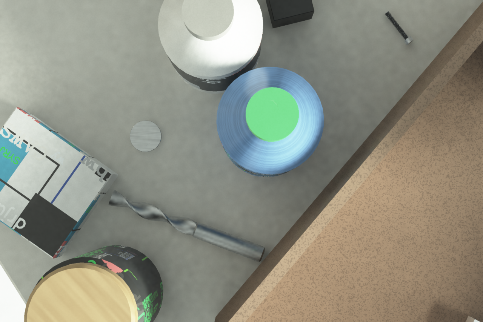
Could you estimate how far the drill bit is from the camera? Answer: approximately 0.64 meters
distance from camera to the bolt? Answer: approximately 0.649 meters
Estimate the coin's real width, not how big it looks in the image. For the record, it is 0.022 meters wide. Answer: 0.022 meters
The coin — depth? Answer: approximately 0.638 meters
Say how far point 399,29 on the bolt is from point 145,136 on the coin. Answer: approximately 0.193 meters
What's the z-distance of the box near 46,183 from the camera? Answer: approximately 0.609 meters
